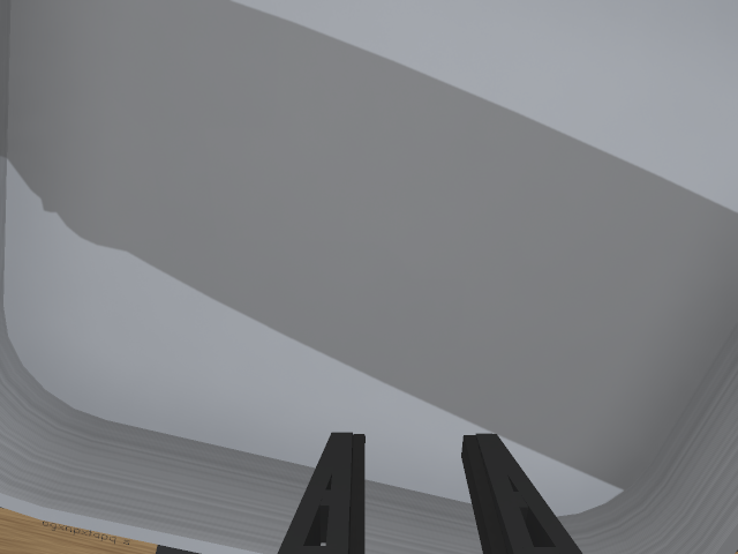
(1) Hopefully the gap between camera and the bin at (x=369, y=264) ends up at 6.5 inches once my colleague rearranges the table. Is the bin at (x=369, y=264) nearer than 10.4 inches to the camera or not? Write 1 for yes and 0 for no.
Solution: 1
